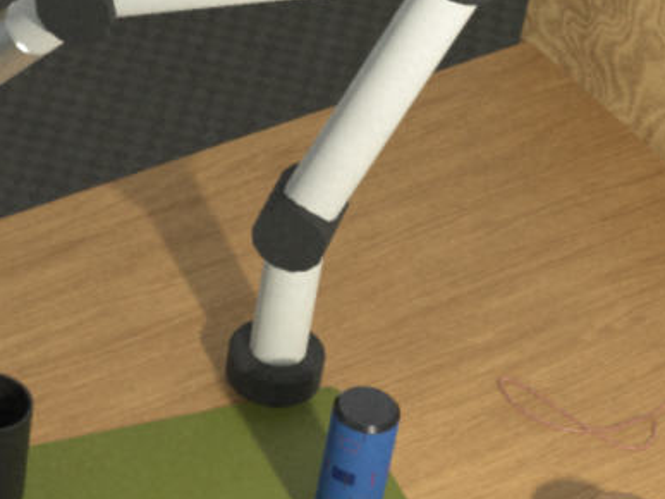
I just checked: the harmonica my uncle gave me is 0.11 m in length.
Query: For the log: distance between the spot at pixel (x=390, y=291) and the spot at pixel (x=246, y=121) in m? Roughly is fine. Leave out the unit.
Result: 1.4
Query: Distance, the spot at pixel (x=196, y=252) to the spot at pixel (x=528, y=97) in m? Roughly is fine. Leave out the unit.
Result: 0.4
